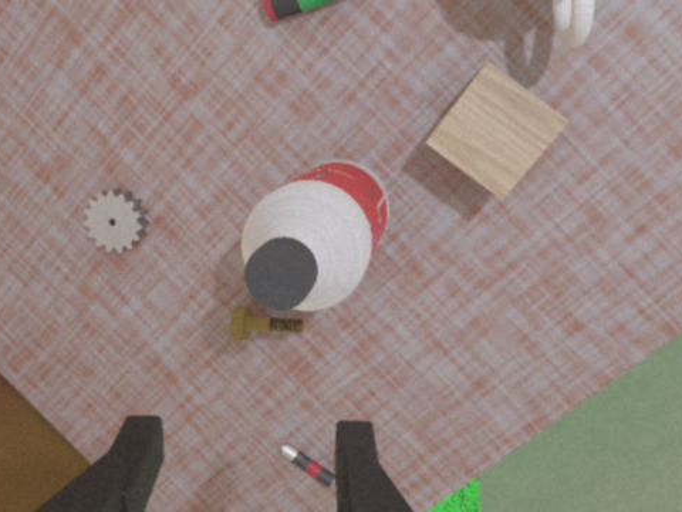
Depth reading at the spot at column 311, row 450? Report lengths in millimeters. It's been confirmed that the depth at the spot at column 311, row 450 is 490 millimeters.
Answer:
490 millimeters
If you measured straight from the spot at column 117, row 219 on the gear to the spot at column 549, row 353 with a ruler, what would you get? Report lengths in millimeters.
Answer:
About 312 millimeters
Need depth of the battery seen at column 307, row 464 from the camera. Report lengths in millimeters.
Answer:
About 483 millimeters
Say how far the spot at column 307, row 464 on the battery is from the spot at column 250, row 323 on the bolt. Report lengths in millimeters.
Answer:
About 118 millimeters
